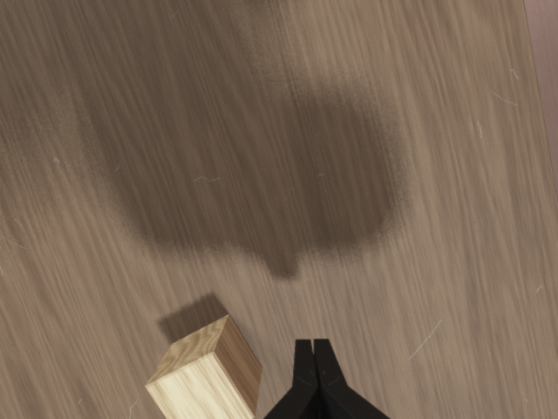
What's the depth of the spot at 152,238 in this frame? 6.6 inches.
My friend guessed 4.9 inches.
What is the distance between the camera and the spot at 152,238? 6.6 inches.
